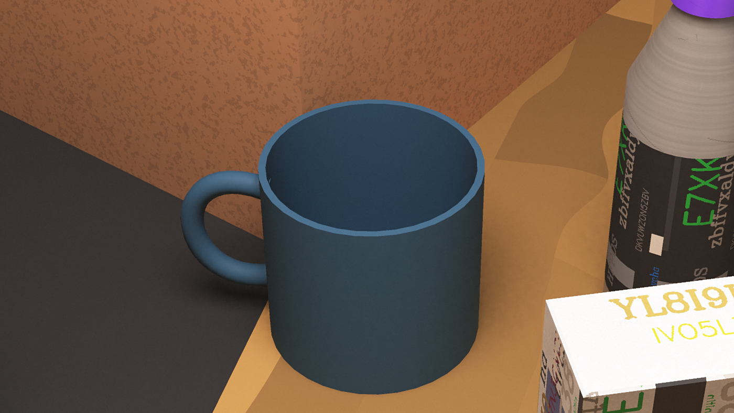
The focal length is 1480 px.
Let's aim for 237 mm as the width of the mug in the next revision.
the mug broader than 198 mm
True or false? false
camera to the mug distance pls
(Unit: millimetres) 573
